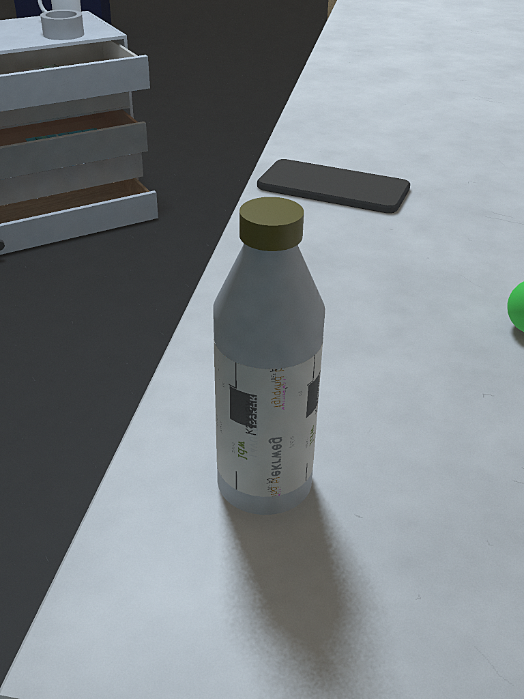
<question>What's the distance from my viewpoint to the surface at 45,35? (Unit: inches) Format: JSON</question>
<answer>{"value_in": 74.7}</answer>
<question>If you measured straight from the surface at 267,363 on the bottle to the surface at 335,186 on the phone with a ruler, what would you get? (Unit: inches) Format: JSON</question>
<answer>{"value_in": 17.6}</answer>
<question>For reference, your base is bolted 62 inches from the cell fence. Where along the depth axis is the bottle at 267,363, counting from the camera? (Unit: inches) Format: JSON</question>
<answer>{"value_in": 14.7}</answer>
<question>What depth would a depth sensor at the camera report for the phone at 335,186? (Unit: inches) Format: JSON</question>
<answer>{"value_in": 30.7}</answer>
